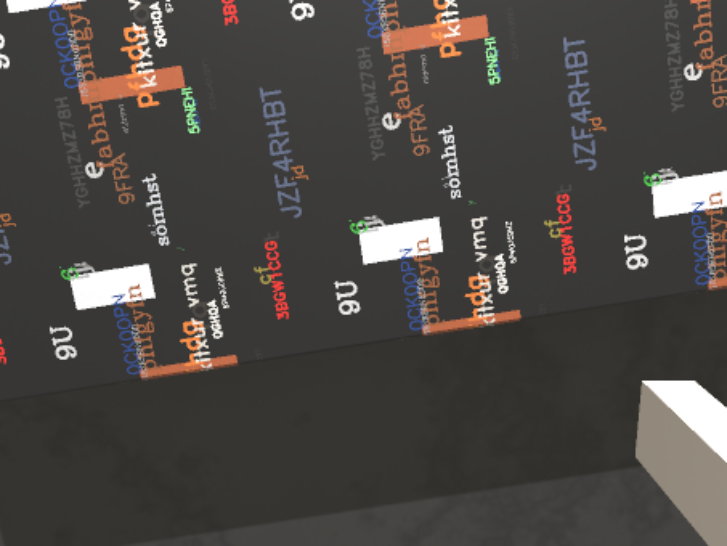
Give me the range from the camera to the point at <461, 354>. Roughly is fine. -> Close to 9 in.
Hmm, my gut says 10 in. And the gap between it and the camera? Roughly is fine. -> I'd estimate 9 in.
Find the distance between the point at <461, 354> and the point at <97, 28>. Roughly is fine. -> The distance is about 5 in.
